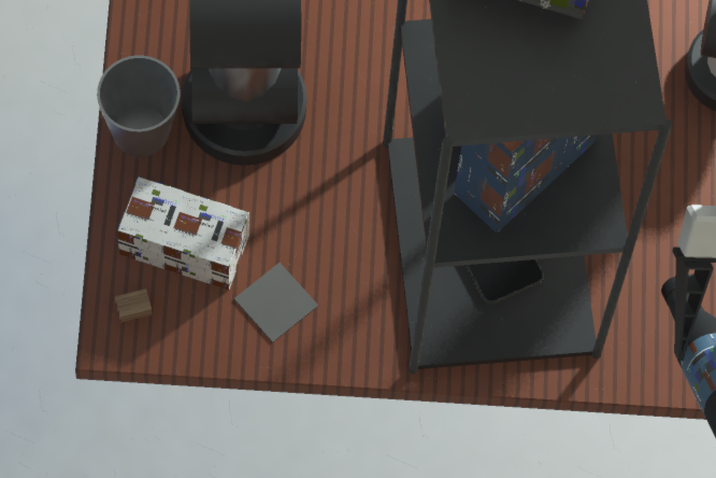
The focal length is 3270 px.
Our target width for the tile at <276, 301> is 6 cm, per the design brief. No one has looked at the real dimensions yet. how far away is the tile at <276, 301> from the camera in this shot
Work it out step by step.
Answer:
Physical size ≈ 6.3 cm
Edge pixels: (254, 321), (297, 283)
Apparent size = sqrt((297 - 254)^2 + (321 - 283)^2) = 57 px
Depth = focal length * physical size / apparent size = 3270 * 6.3 / 57 = 361.4 cm
